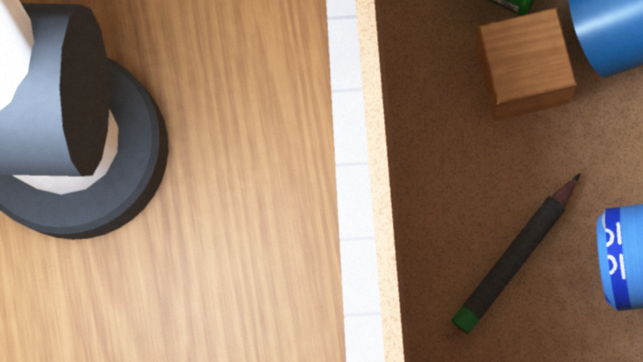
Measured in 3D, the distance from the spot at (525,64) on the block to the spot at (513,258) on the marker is 12.6 cm.
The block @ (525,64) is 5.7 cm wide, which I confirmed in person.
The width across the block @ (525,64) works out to 5.7 cm.
